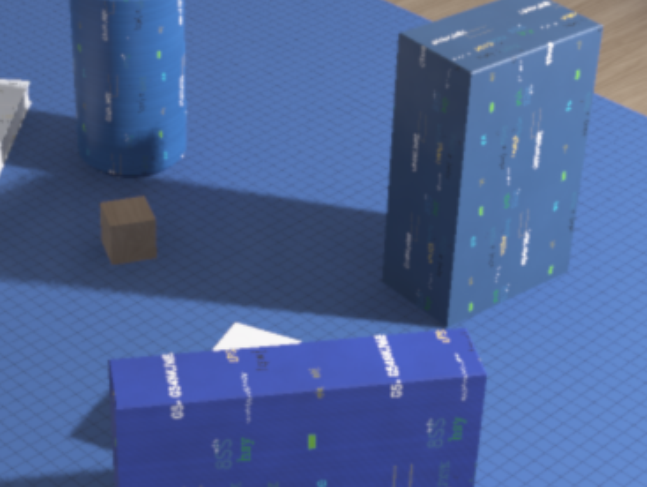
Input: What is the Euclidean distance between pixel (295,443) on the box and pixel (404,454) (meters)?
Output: approx. 0.053 metres
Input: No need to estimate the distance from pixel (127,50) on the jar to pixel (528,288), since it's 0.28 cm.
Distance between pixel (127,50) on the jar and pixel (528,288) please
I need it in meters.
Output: Roughly 0.28 metres. The 0.28 cm figure must have the wrong number or unit.
